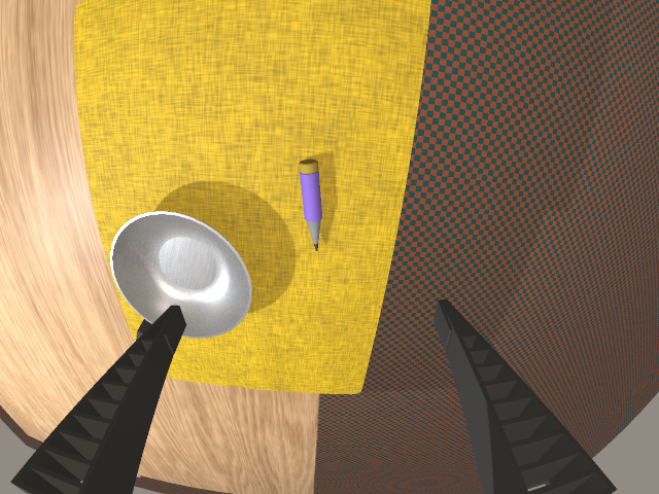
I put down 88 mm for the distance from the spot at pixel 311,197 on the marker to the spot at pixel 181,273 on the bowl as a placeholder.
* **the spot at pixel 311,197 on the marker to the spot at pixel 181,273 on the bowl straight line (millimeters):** 192
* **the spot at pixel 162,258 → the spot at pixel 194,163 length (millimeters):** 131
